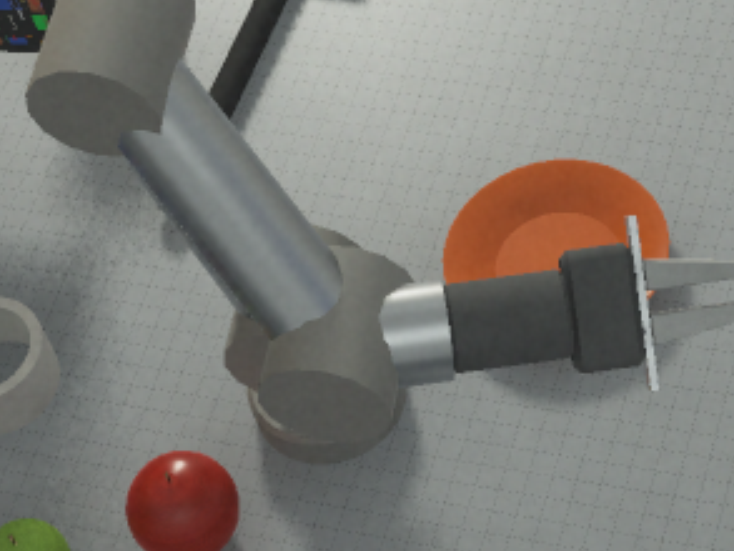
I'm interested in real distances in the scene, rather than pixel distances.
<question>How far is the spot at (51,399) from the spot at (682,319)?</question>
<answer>0.55 m</answer>
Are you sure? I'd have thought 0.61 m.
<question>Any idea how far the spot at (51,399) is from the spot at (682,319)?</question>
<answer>0.55 m</answer>
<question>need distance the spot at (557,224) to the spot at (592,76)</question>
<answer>0.15 m</answer>
